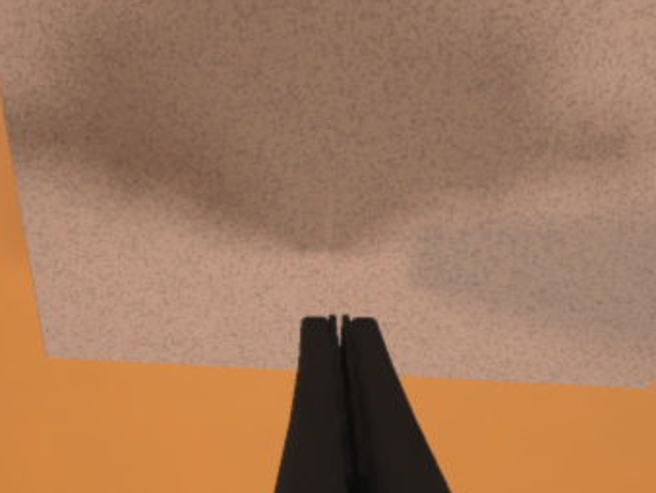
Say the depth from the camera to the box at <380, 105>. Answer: 134 millimeters
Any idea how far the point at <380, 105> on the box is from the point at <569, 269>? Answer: 65 millimeters
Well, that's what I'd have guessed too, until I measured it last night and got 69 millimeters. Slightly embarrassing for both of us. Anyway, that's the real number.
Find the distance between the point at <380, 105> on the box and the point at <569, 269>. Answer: 69 millimeters
